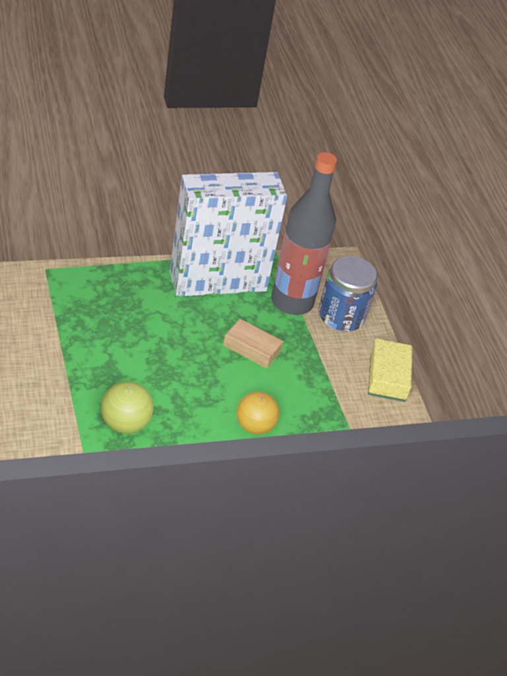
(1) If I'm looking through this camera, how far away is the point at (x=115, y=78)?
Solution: Approximately 3.478 m.
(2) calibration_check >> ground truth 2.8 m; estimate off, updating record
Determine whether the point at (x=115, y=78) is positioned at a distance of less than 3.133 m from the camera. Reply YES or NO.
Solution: YES.
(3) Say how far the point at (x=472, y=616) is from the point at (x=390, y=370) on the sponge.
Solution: Approximately 0.466 m.
